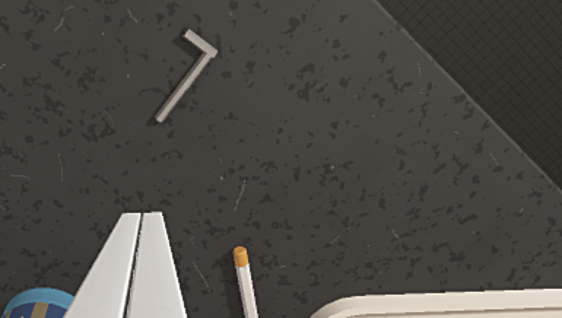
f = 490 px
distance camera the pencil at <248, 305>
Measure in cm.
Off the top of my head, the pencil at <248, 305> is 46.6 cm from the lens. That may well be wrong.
34.4
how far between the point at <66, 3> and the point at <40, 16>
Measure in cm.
1.6
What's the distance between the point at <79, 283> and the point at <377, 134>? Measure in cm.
22.1
